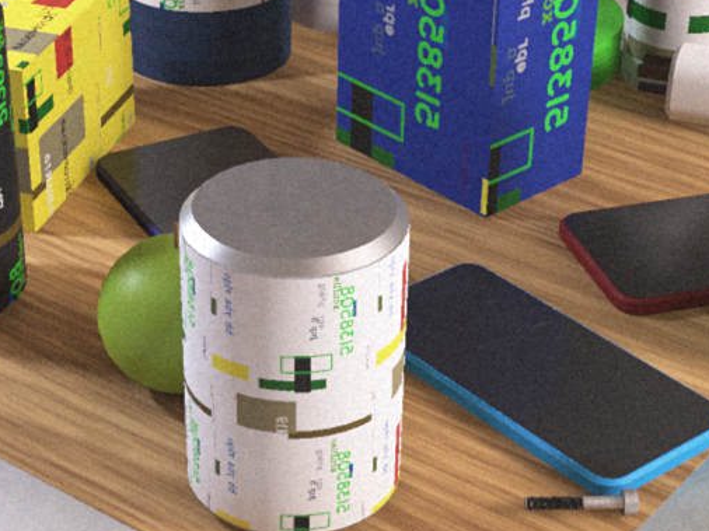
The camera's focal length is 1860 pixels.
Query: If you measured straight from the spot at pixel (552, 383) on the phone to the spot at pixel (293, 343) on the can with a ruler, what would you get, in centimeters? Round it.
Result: approx. 15 cm
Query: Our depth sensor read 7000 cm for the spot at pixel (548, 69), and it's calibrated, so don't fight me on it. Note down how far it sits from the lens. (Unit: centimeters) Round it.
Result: That 7000 cm doesn't fit this picture. I'd estimate 80 cm.
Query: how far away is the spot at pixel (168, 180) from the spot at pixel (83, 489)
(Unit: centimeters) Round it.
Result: approx. 21 cm
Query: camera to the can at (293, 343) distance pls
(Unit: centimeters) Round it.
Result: approx. 58 cm
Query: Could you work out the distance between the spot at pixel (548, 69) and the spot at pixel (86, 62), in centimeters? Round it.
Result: approx. 20 cm
